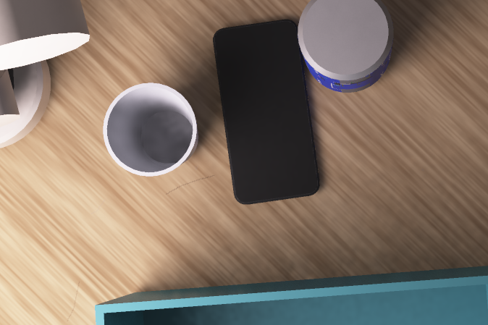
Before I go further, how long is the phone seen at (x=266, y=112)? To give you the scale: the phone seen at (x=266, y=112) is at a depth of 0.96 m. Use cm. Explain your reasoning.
Distance from the camera = 96.0 cm (your figure)
Edges: (253, 24), (278, 199)
Apparent size = sqrt((278 - 253)^2 + (199 - 24)^2) = 177 px
Focal length ≈ 1350 px
Actual size = distance from the camera * apparent size / focal length = 96.0 * 177 / 1350 = 12.6 cm
